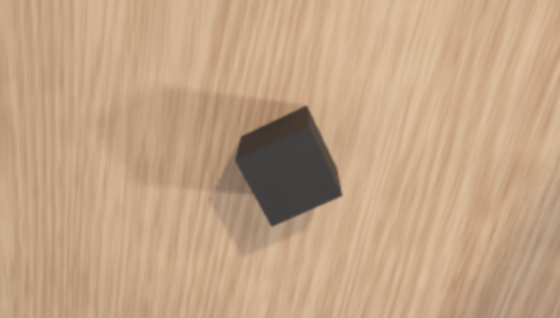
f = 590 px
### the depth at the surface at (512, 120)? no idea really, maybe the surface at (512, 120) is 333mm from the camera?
Approx. 243mm.

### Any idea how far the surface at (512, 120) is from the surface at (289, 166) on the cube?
Approx. 97mm.

